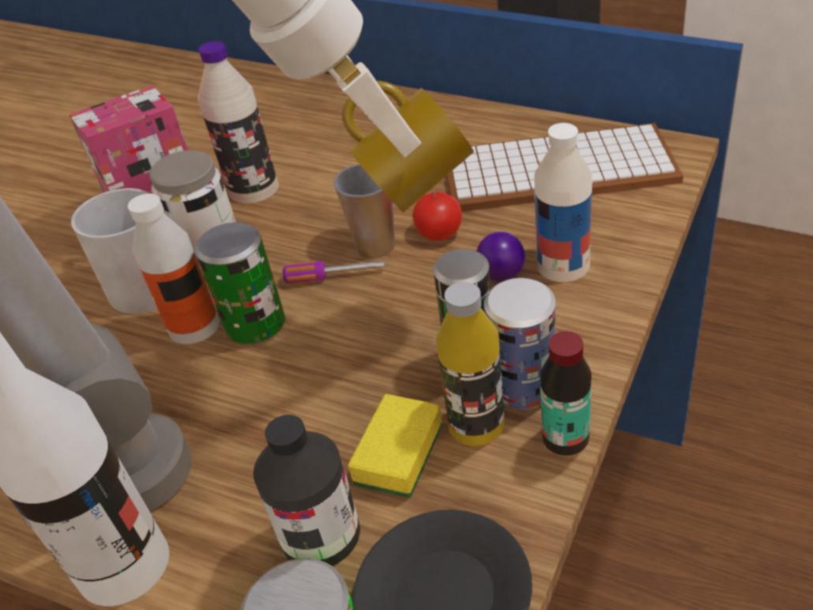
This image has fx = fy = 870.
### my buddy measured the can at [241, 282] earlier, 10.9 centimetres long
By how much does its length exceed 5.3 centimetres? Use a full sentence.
That would be 5.6 centimetres.

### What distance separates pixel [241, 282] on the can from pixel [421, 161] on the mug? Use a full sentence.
A straight line from pixel [241, 282] on the can to pixel [421, 161] on the mug would be 20.2 centimetres long.

